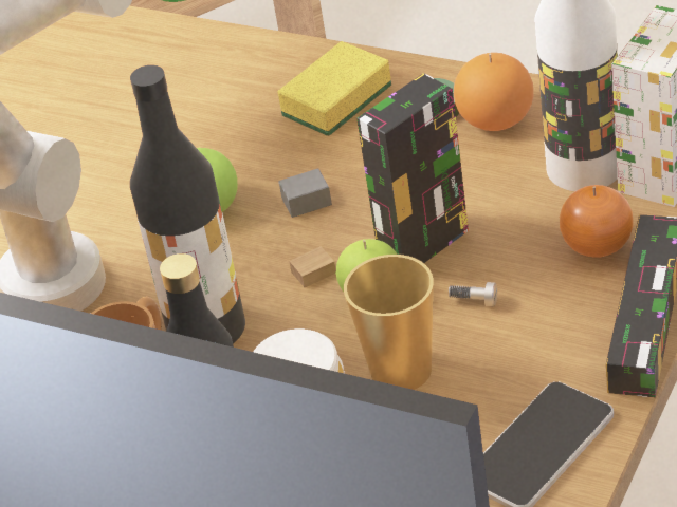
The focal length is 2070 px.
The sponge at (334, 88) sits 7.1 ft from the camera.
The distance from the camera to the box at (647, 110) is 6.4 ft.
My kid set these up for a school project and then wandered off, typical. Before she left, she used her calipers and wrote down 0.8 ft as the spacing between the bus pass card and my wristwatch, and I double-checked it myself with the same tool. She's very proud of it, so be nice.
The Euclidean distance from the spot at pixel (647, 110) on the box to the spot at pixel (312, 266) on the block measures 1.2 ft.
